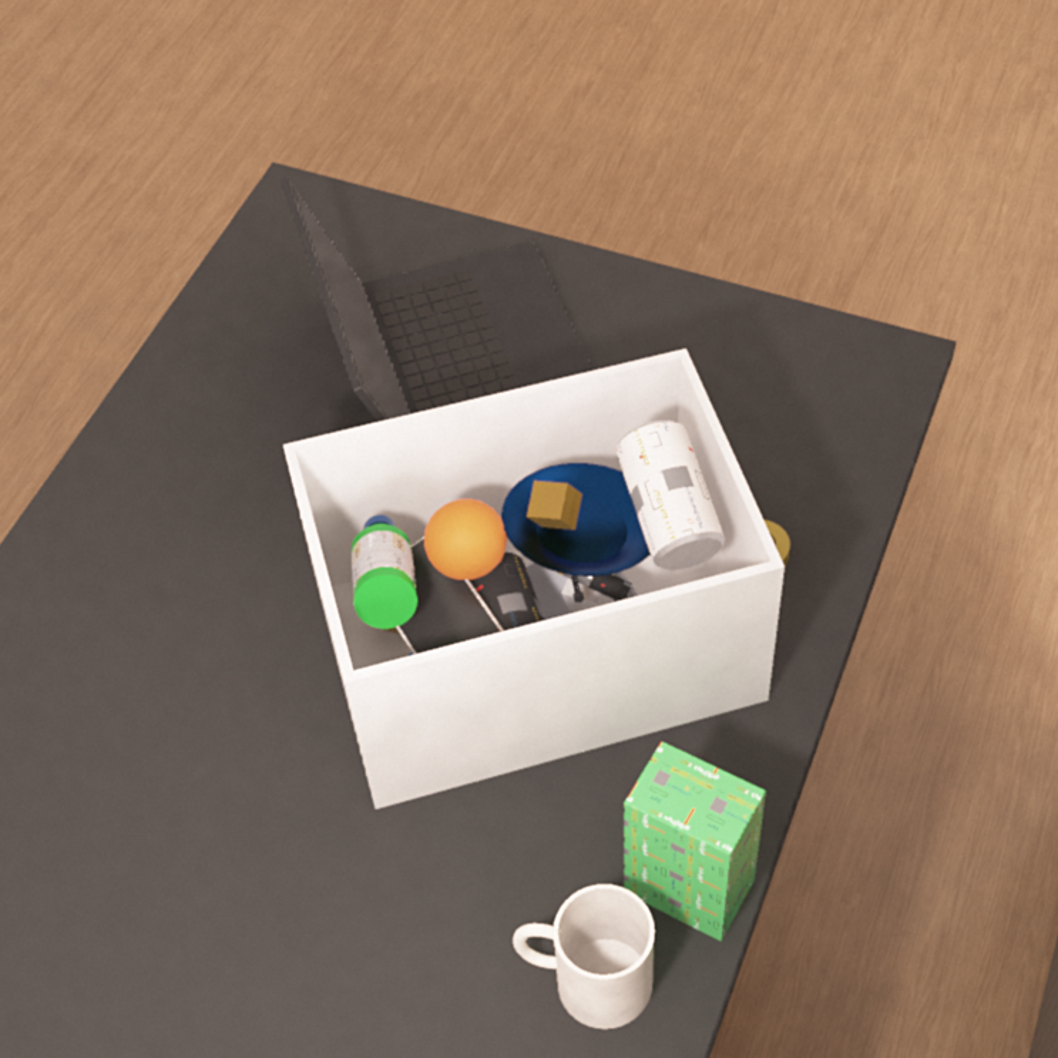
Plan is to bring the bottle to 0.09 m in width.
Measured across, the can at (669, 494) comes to 0.06 m.
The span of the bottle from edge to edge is 0.05 m.
